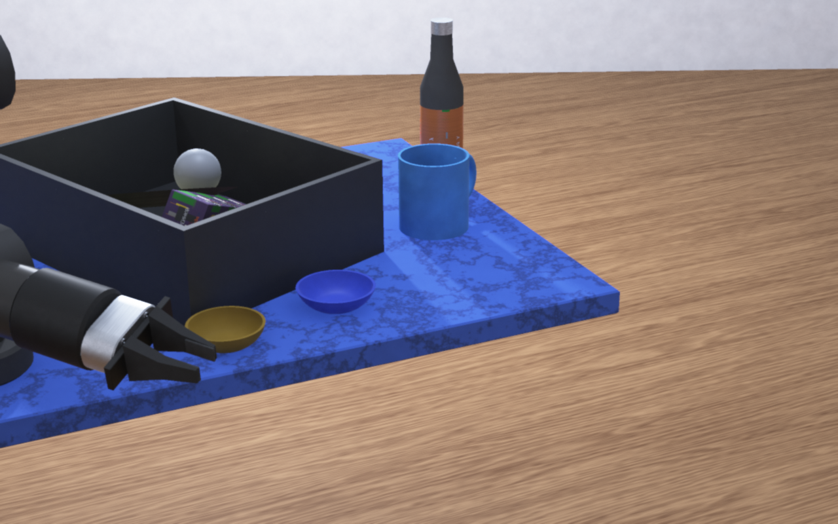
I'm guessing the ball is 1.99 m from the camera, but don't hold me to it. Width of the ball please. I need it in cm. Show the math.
Distance from the camera ≈ 155.4 cm
Opposite edges: (173, 169), (220, 167)
Apparent size = √((220 - 173)² + (169 - 167)²) = 47 px
Focal length ≈ 1300 px
Actual size = distance from the camera × apparent size / focal length = 155.4 × 47 / 1300 = 5.6 cm
